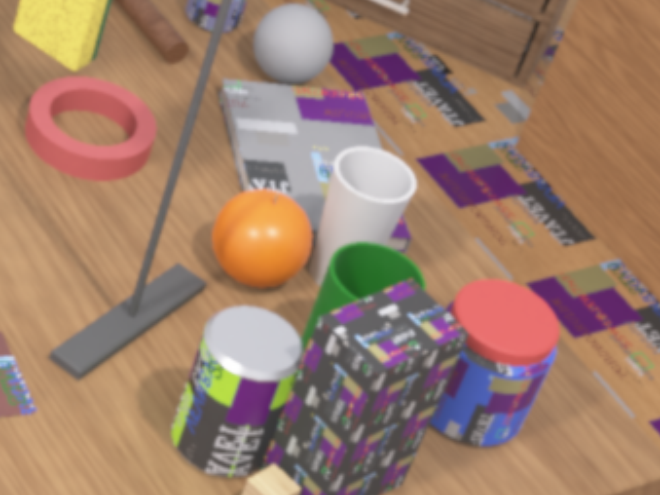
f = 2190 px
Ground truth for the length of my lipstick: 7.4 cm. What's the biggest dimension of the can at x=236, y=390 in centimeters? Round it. 12 cm.
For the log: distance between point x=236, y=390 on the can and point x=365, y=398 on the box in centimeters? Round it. They're about 10 cm apart.
